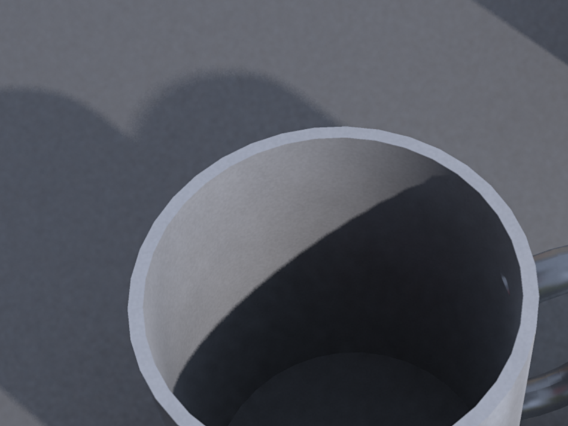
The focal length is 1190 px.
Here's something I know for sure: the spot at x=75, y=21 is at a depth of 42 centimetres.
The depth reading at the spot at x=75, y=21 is 42 centimetres.
